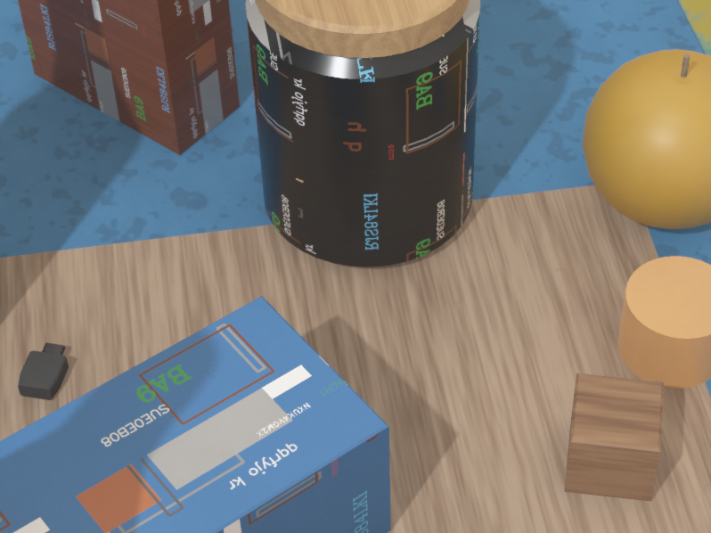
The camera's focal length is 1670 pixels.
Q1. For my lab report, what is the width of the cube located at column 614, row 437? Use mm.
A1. about 33 millimetres

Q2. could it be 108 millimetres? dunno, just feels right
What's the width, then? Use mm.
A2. about 33 millimetres

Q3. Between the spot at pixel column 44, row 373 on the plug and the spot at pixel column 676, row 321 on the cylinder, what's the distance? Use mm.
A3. about 244 millimetres

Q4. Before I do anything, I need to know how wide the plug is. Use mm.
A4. about 16 millimetres

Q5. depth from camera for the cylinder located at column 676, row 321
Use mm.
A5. about 636 millimetres

